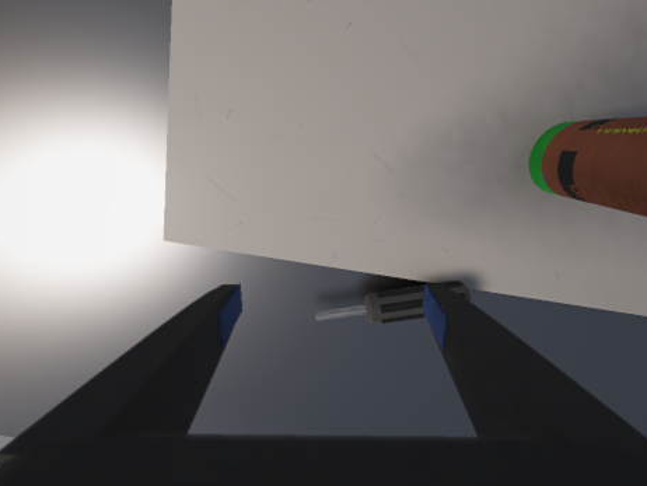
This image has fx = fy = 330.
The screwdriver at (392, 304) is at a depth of 25.2 cm.
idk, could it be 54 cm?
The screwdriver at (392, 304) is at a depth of 25.2 cm.
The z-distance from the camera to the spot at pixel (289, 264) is 26.9 cm.
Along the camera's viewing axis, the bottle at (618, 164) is 16.8 cm out.
